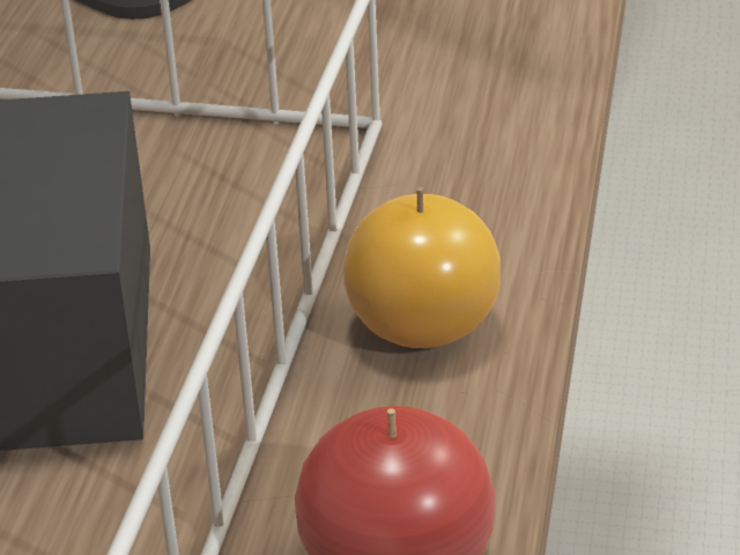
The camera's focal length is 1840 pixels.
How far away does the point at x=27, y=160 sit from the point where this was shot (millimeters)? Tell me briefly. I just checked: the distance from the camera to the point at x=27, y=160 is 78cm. 780 millimeters from the camera.
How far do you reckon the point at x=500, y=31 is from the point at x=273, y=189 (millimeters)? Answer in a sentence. It comes to 317 millimeters.
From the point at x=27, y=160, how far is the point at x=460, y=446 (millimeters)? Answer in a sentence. It comes to 239 millimeters.
